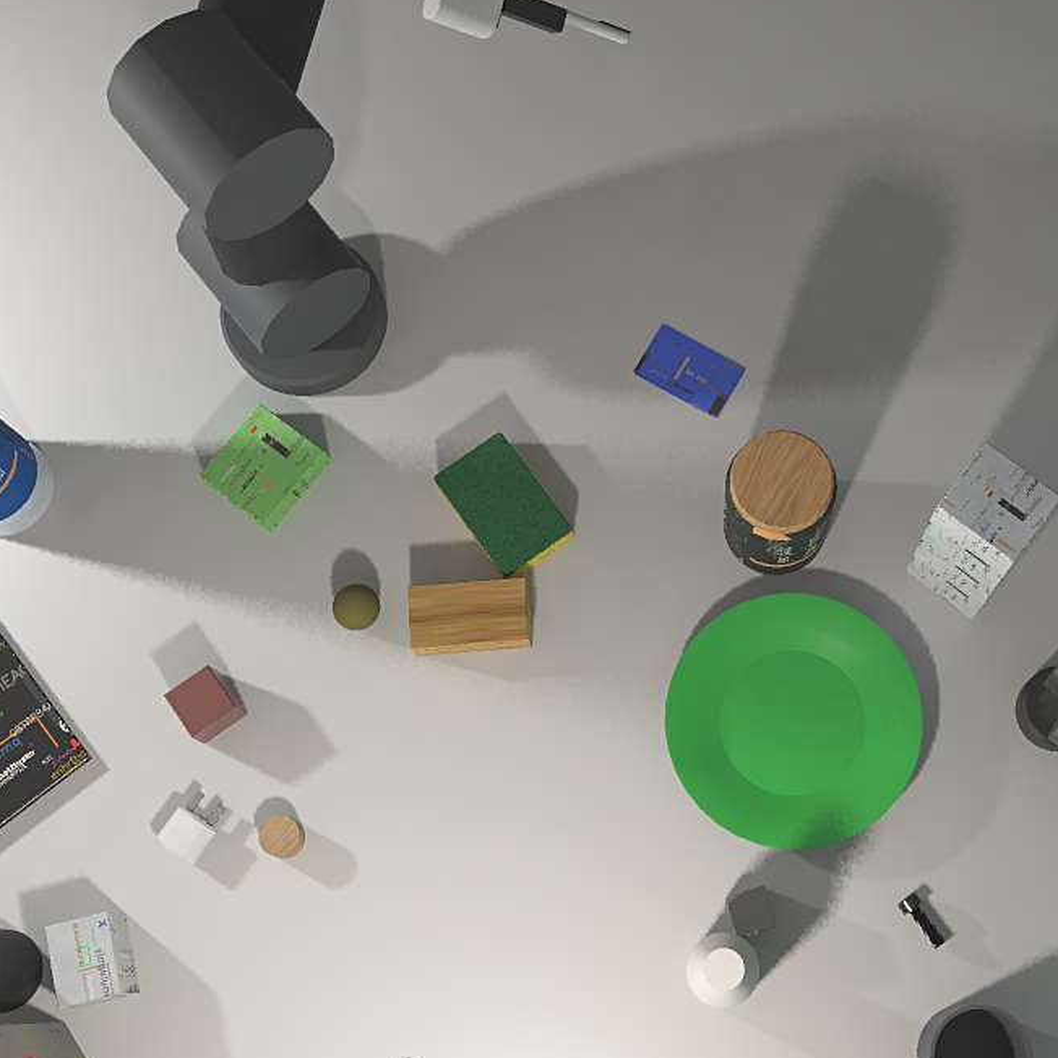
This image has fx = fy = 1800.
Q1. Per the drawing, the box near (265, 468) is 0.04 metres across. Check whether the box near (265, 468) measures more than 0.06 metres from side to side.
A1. No.

